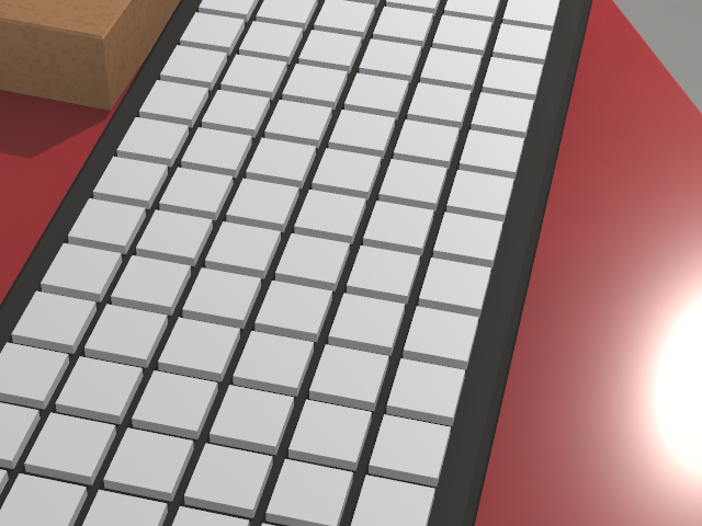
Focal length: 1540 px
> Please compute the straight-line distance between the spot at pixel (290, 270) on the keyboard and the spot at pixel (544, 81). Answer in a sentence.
I get 0.117 meters.
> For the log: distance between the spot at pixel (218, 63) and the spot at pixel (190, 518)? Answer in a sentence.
They're about 0.174 meters apart.
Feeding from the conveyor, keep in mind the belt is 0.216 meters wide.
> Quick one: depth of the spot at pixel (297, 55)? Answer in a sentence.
It's roughly 0.476 meters from the lens.
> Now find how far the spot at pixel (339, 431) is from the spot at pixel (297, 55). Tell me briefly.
Around 0.157 meters.
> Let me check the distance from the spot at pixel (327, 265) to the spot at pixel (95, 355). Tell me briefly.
Around 0.065 meters, point to point.
